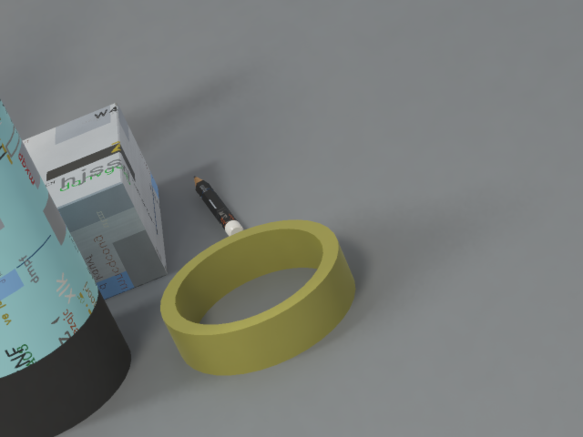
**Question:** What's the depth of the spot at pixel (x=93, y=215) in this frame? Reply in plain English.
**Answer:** The depth is 0.797 meters.

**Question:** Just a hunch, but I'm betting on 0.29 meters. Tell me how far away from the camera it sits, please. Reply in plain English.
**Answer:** Estimated at 0.797 meters.

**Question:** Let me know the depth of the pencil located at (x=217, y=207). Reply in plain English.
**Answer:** It's about 0.847 meters away.

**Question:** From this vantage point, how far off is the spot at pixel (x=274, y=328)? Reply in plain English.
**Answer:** Around 0.699 meters.

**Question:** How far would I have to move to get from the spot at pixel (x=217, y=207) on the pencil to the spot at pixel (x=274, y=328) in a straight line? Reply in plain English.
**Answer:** About 0.161 meters.

